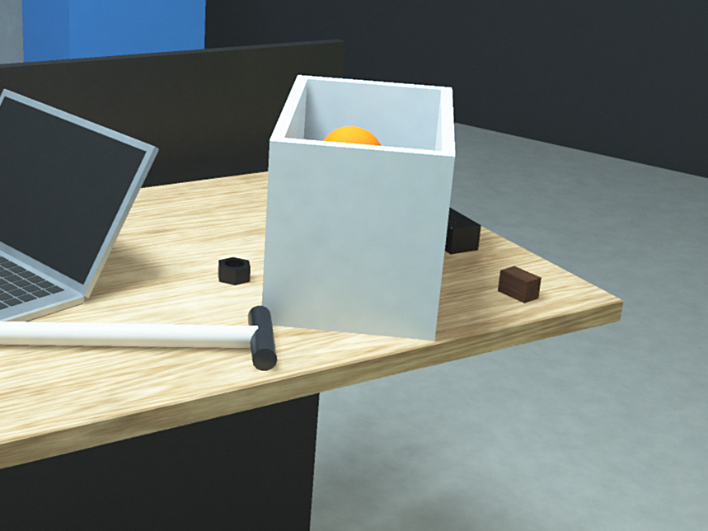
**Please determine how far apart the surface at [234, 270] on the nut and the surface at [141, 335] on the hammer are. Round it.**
21 cm

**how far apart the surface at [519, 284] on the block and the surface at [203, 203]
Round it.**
50 cm

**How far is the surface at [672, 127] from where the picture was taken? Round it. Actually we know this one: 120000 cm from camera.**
That 120000 cm doesn't fit this picture. I'd estimate 490 cm.

